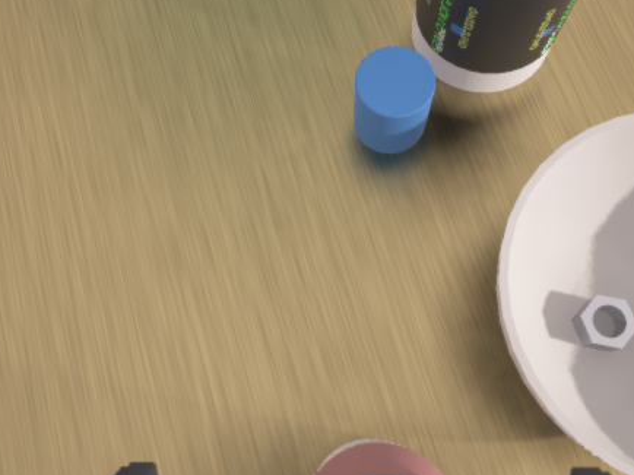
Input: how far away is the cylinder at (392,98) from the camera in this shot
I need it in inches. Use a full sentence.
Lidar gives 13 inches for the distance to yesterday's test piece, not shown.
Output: Measured from the camera, the cylinder at (392,98) is 9.4 inches away.
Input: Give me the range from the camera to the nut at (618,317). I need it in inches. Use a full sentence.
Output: Measured from the camera, the nut at (618,317) is 9.2 inches away.
